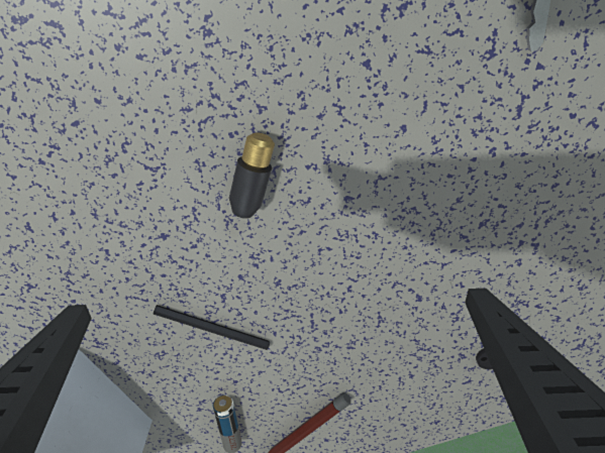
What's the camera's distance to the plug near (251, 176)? approximately 20 centimeters
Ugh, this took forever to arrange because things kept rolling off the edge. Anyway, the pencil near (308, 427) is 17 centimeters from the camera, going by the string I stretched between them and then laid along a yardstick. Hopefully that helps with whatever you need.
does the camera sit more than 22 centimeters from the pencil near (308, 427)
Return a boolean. false
